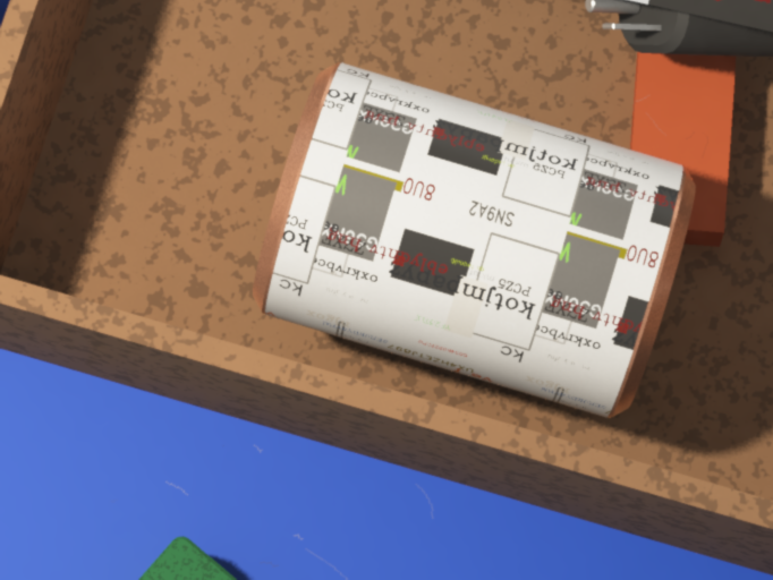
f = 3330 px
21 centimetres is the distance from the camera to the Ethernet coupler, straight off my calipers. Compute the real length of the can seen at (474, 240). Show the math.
Depth: about 90.2 cm
Edges: (280, 181), (666, 298)
Span in pixels = sqrt((666 - 280)^2 + (298 - 181)^2) = 403 px
Actual span = depth * span in pixels / focal length = 90.2 * 403 / 3330 = 10.9 cm
